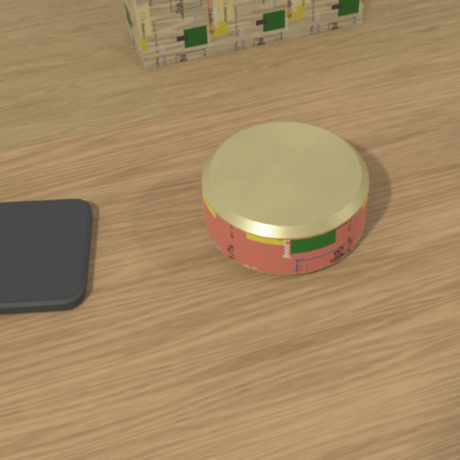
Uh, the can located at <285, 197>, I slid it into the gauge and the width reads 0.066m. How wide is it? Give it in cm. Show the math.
True span = 6.6 cm (from the question)
There's nothing to calculate: the width is 6.6 cm.
